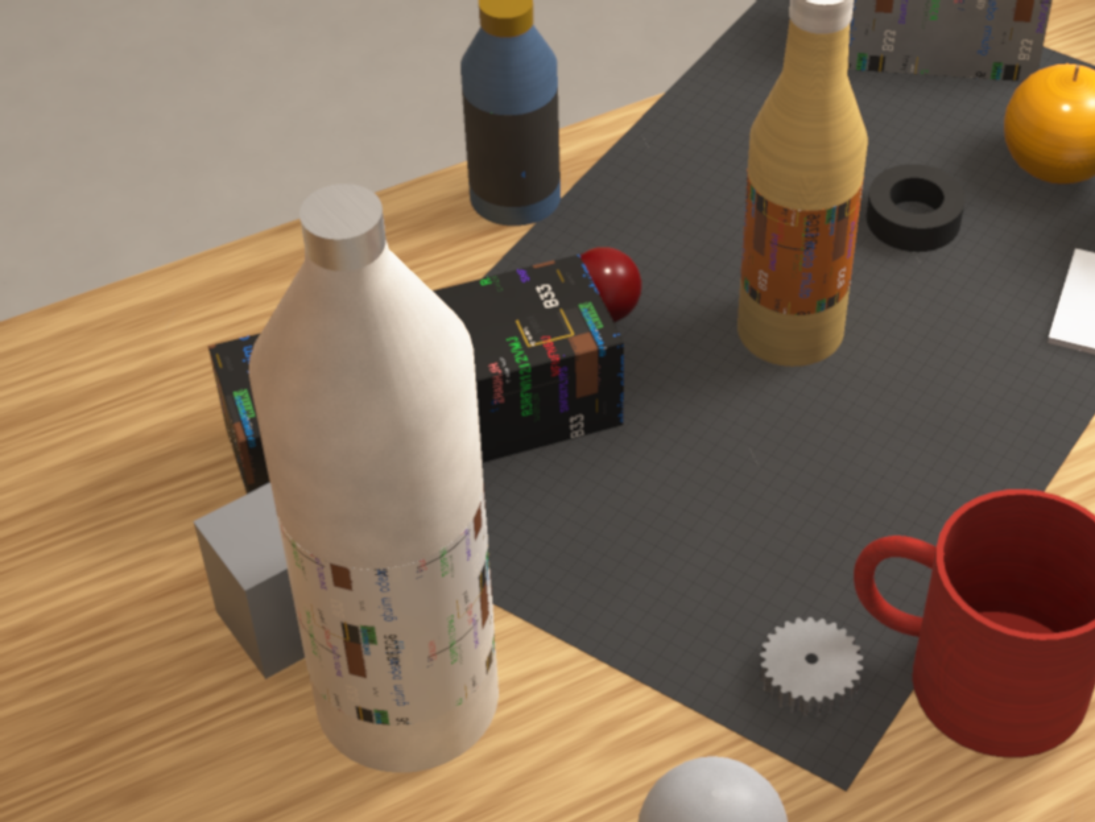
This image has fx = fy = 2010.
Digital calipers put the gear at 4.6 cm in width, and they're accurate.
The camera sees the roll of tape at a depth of 112.3 cm.
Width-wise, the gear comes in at 4.6 cm.
